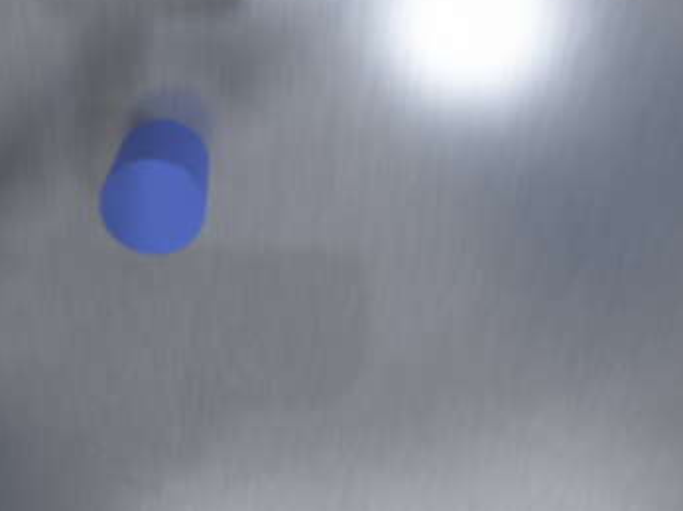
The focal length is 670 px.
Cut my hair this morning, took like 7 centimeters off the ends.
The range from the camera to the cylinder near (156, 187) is 15 centimeters.
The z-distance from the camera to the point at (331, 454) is 24 centimeters.
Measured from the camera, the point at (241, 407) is 23 centimeters away.
